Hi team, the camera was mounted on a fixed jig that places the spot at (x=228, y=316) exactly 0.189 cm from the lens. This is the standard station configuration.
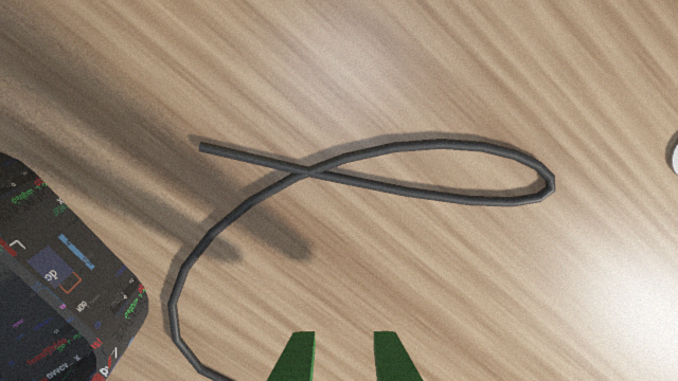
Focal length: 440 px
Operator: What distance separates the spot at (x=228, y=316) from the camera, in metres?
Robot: I think there's been a mix-up: it looks like 0.189 meters, not 0.189 cm.
